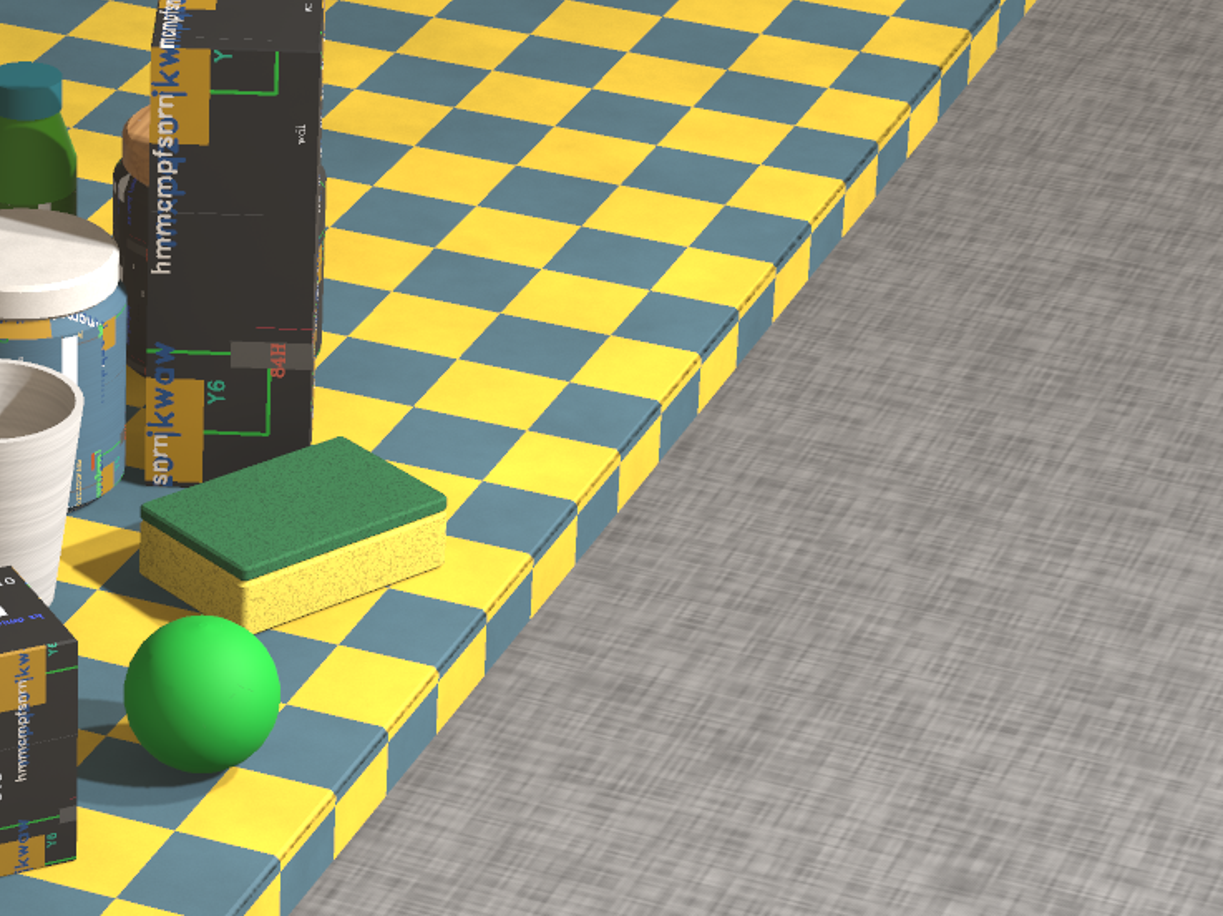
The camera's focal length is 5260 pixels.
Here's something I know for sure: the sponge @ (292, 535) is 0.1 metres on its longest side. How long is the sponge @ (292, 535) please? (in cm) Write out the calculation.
Real size: about 10.0 cm (as stated)
Answer: 10.0 cm
